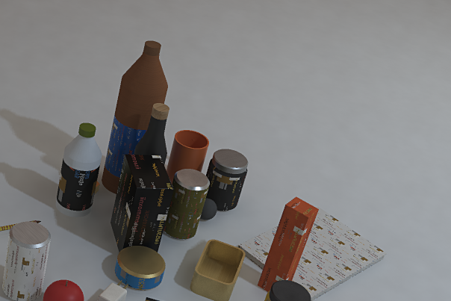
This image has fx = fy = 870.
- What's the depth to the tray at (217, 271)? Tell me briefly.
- 156 centimeters.
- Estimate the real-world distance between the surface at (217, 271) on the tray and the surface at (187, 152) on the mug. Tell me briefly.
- Around 26 centimeters.
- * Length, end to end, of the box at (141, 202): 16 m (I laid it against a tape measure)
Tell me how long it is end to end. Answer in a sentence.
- I think there's been a mix-up: it looks like 16 centimeters, not 16 m.
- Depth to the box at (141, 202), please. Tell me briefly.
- Maybe 148 centimeters.
